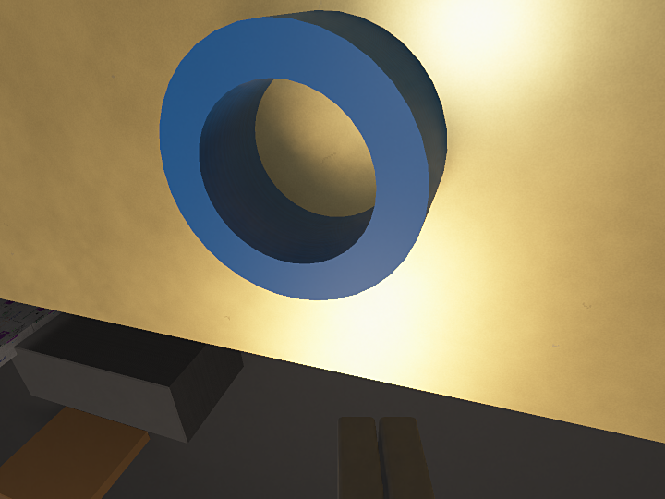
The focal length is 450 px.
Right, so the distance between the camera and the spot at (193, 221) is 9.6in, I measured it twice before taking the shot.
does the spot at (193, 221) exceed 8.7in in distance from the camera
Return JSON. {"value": true}
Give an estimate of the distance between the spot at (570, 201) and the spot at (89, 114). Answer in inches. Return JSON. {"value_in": 12.1}
